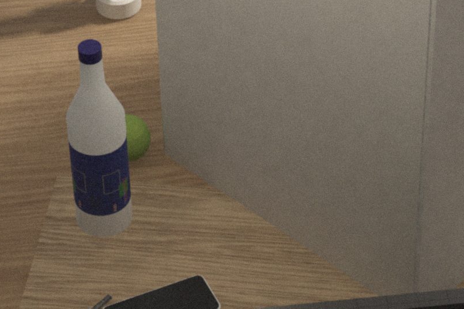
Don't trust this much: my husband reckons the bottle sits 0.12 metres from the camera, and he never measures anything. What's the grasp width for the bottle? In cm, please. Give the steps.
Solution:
Depth ≈ 253.3 cm
Edge pixels: (68, 140), (126, 135)
Size in pixels = √((126 - 68)² + (140 - 135)²) = 58 px
Focal length ≈ 1960 px
True size = depth × size in pixels / focal length = 253.3 × 58 / 1960 = 7.5 cm
